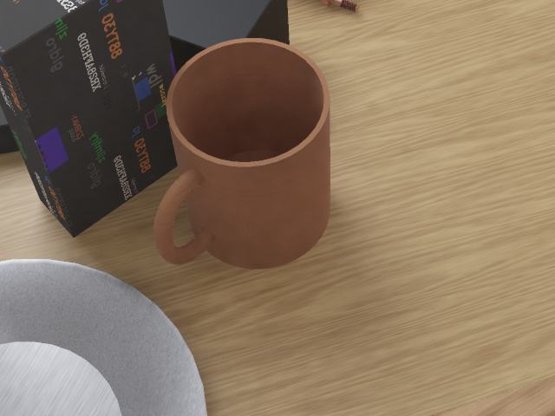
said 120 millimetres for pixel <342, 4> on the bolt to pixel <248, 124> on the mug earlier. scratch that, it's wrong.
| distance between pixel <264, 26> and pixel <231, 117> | 67 millimetres |
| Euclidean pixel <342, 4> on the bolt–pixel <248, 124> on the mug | 136 millimetres |
